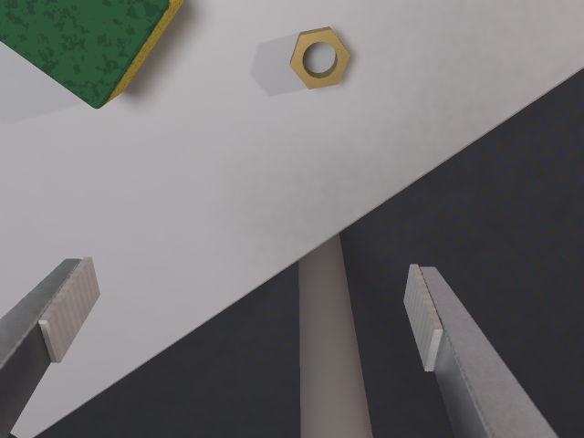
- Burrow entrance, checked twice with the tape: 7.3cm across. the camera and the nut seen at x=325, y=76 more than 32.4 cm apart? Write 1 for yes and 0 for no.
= 0
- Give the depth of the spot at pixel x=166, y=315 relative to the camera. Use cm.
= 31.7
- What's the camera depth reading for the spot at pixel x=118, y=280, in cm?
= 30.4
